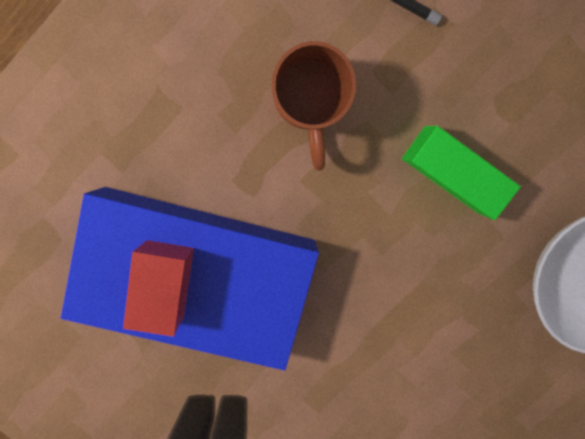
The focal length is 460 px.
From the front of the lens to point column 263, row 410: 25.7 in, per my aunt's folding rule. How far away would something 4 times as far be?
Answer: 102.8 in
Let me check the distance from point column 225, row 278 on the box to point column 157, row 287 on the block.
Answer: 3.3 in
